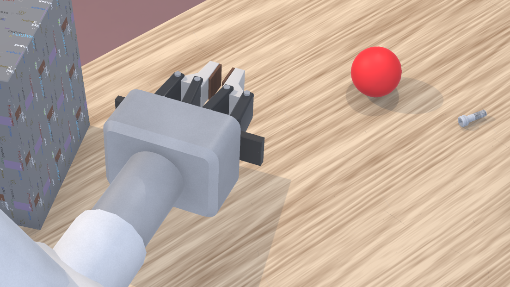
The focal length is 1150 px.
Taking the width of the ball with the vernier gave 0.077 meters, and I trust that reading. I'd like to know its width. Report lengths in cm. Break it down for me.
True span = 7.7 cm (as stated)
No estimate is needed, so the answer is 7.7 cm.
